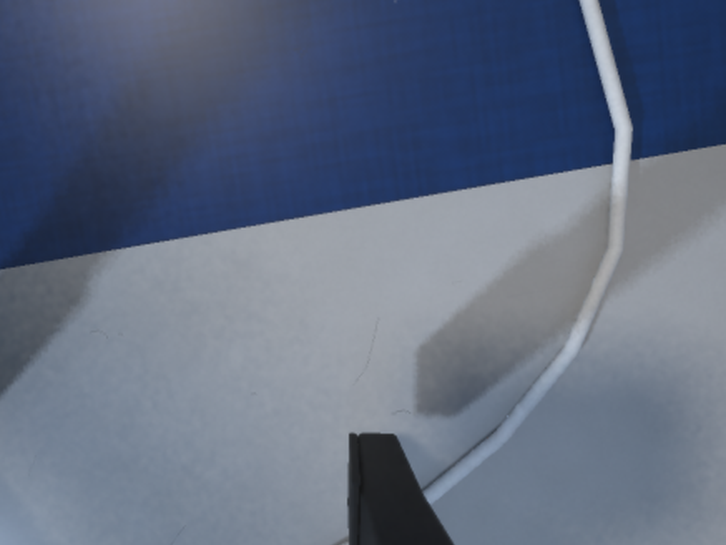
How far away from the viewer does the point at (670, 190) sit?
13.3 cm

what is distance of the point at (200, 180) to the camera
13 cm

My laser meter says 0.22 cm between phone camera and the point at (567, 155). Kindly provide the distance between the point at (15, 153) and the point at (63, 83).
1.8 cm

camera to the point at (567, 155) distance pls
I think there's been a mix-up: it looks like 13.1 cm, not 0.22 cm.

